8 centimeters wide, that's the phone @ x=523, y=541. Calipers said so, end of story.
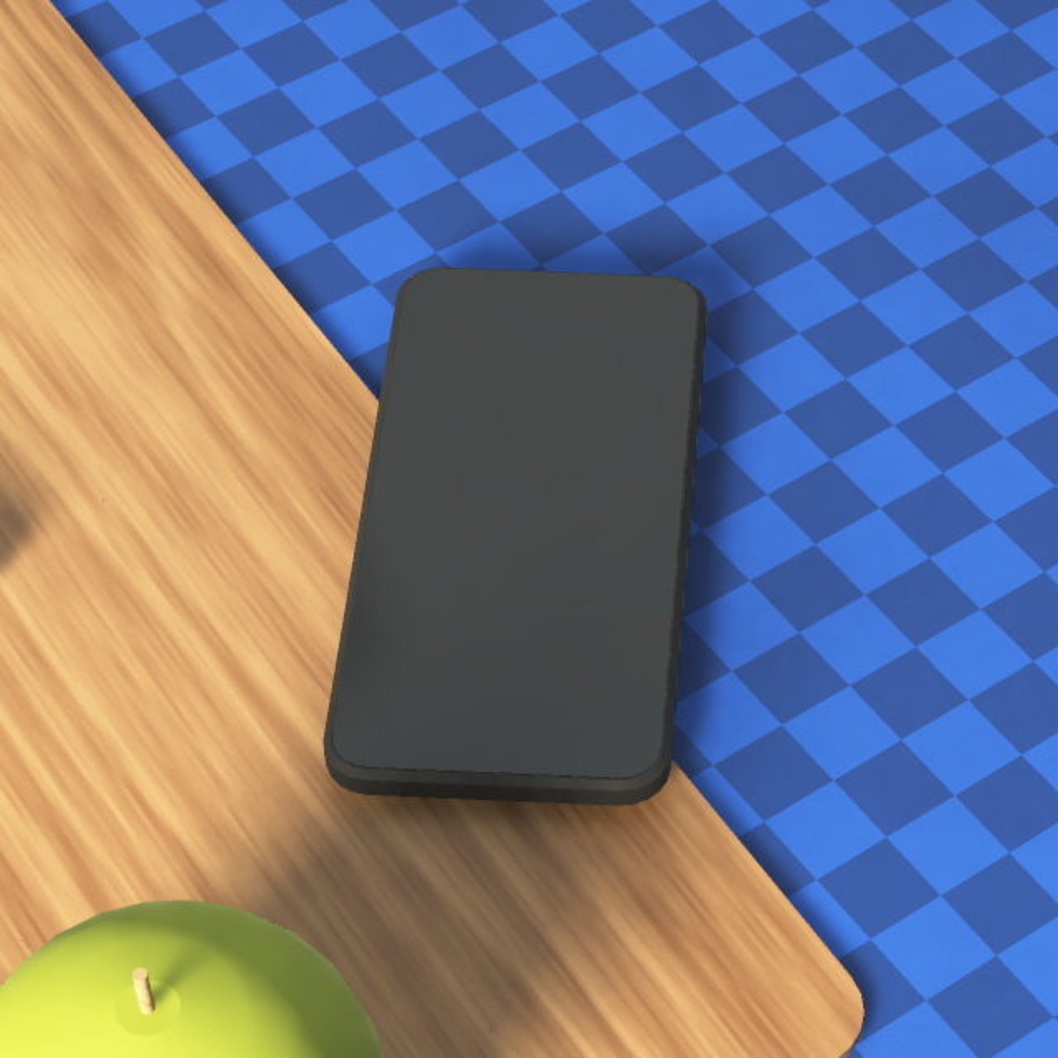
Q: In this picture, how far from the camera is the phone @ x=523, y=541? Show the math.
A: Physical size = 8.0 cm, as given
Endpoints: (359, 522), (687, 549)
Apparent size = √((687 − 359)² + (549 − 522)²) = 329 px
Focal length ≈ 3410 px
Distance = focal length × physical size ÷ apparent size = 3410 × 8.0 ÷ 329 = 82.9 cm
